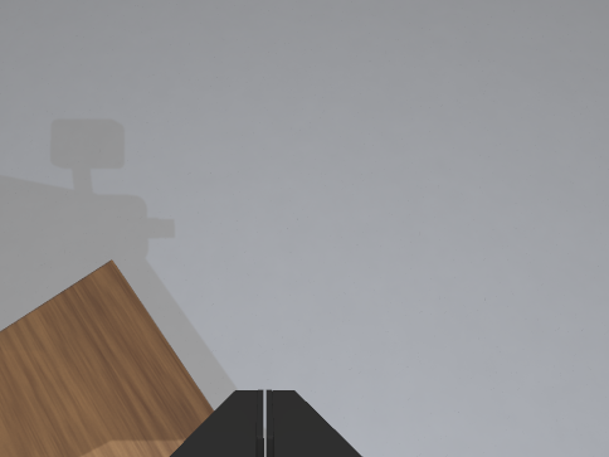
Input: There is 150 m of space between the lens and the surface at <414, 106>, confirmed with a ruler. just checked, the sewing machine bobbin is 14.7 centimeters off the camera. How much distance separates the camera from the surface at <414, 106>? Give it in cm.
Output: Roughly 147.7 centimeters. The 150 m figure must have the wrong number or unit.
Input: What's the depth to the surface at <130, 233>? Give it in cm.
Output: That's 127 centimeters.
